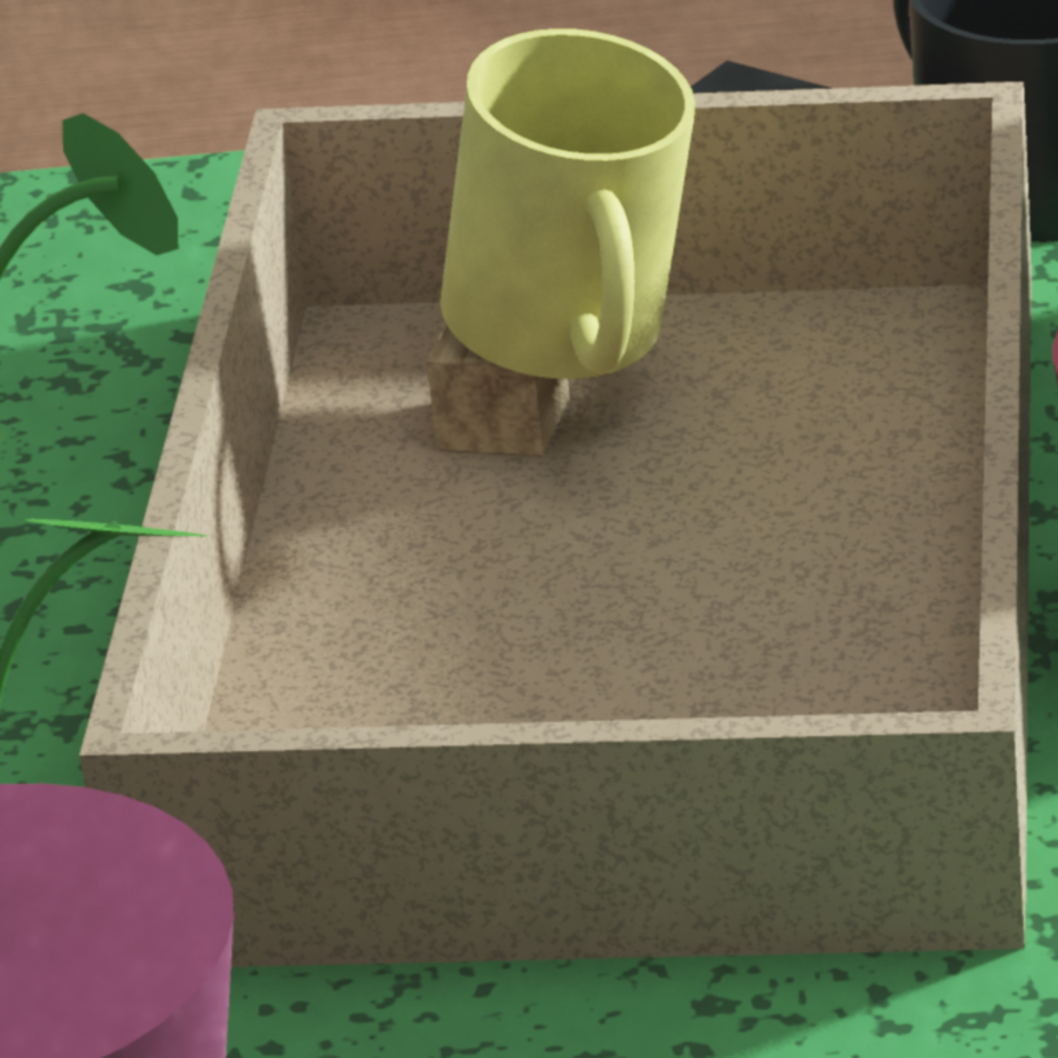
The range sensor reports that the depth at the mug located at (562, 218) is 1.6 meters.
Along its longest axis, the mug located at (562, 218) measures 0.1 meters.
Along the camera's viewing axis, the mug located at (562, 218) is 1.6 meters out.
